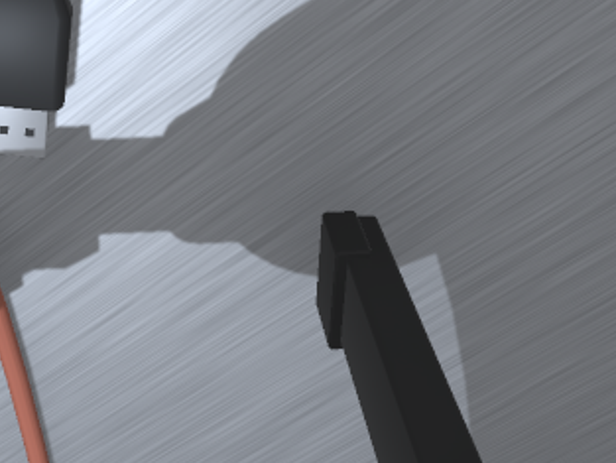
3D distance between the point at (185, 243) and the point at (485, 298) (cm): 7.3
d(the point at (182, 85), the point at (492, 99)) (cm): 6.5
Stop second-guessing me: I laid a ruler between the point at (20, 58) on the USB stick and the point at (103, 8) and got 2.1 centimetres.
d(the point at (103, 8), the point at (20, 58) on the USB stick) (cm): 2.1
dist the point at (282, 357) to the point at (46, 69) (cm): 10.4
